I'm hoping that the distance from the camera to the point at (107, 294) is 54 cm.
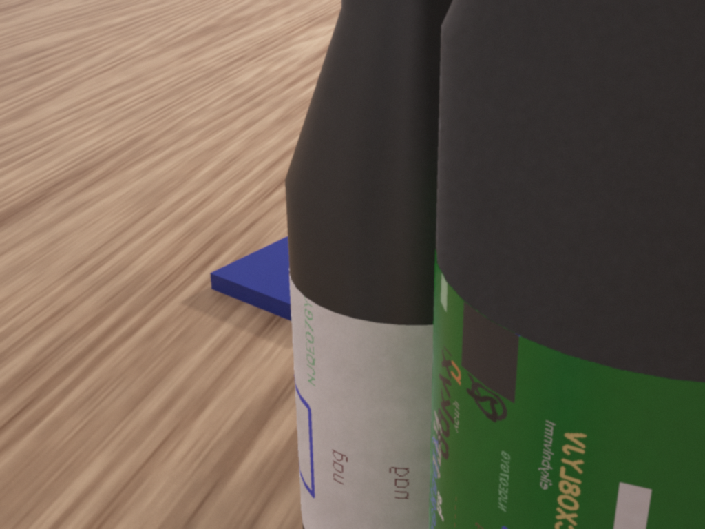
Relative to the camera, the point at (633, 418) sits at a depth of 12.1 cm.
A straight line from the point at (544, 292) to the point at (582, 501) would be 3.1 cm long.
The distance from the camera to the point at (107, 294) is 46.8 cm.
